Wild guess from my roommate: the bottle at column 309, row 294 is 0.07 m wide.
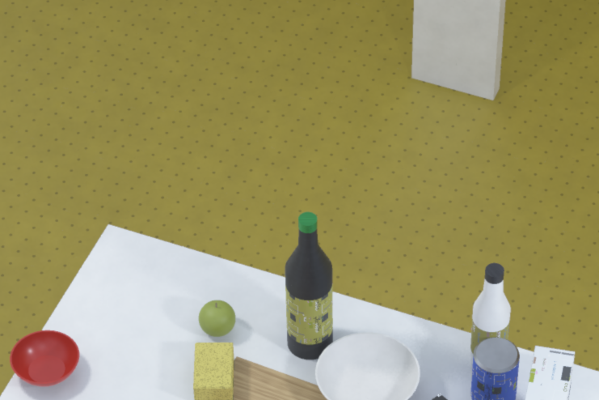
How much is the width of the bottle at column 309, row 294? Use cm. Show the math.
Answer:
Depth ≈ 364.4 cm
Edges: (285, 286), (331, 285)
Size in the image = √((331 - 285)² + (286 - 285)²) = 46 px
Focal length ≈ 2280 px
Real size = depth × size in the image / focal length = 364.4 × 46 / 2280 = 7.4 cm
